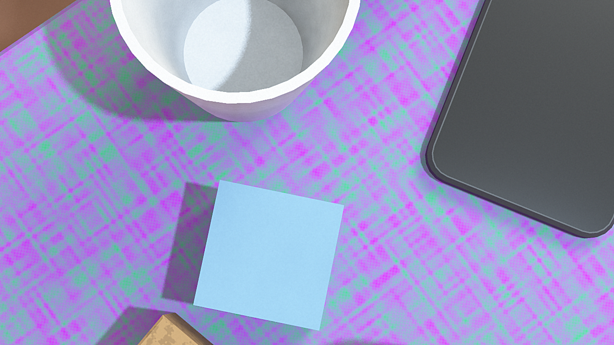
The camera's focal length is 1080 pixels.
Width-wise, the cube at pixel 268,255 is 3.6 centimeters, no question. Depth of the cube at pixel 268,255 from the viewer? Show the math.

Real size = 3.6 cm (your figure)
Endpoints: (206, 242), (331, 267)
Size in pixels = √((331 - 206)² + (267 - 242)²) = 127 px
Distance = focal length × real size / size in pixels = 1080 × 3.6 / 127 = 30.6 cm
